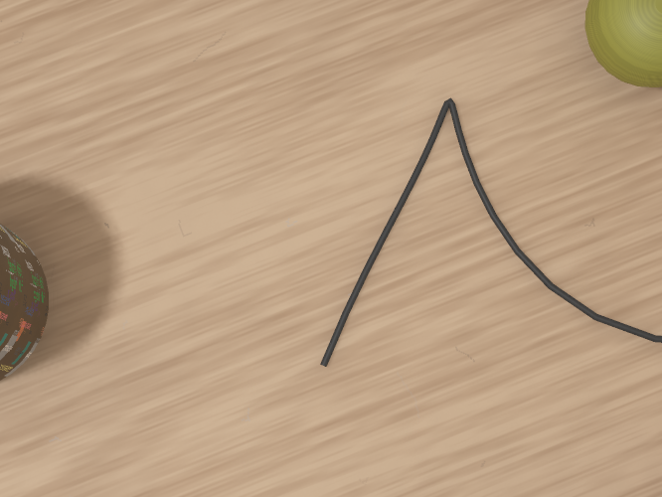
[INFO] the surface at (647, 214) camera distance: 73.7 centimeters
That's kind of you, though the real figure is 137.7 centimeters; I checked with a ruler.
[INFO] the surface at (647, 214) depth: 137.7 centimeters
